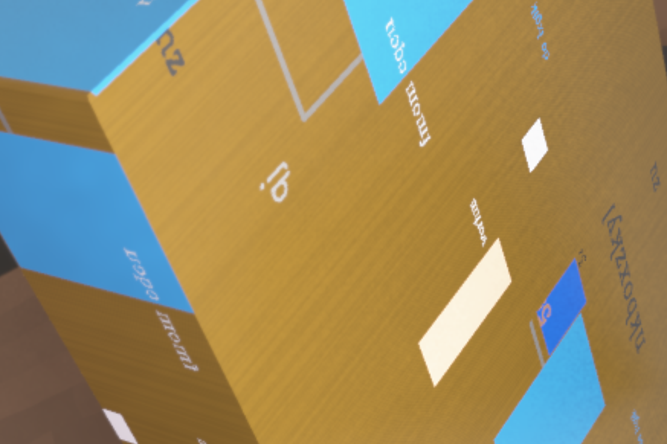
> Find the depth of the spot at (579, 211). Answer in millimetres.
430 millimeters
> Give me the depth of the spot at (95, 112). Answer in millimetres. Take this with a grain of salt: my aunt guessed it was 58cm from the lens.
275 millimeters
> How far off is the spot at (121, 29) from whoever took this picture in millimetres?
290 millimeters
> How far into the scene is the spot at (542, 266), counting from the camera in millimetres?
418 millimeters
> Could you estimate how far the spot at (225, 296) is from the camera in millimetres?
312 millimeters
